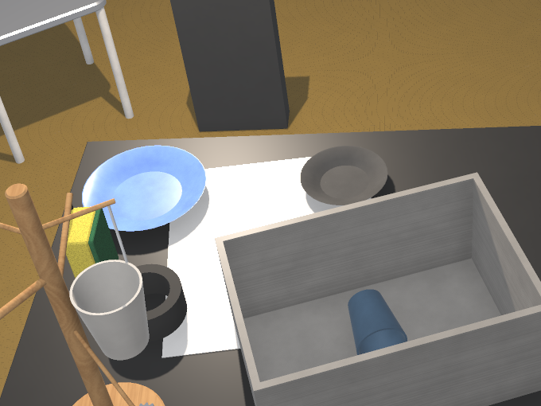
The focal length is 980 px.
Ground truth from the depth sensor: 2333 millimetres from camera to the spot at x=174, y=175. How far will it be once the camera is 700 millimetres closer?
1633 millimetres
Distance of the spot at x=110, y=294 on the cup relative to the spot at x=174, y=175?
Approximately 741 millimetres
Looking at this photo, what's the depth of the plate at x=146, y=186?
Approximately 2318 millimetres
